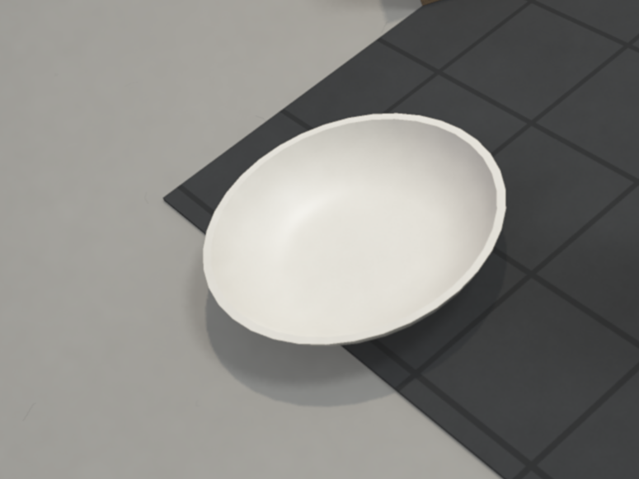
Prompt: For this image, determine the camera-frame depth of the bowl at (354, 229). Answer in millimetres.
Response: About 475 mm.

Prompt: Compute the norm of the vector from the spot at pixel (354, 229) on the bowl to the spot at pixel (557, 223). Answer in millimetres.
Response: Straight line: 75 mm.

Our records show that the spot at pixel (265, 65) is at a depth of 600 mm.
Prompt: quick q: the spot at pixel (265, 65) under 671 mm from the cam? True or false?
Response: True

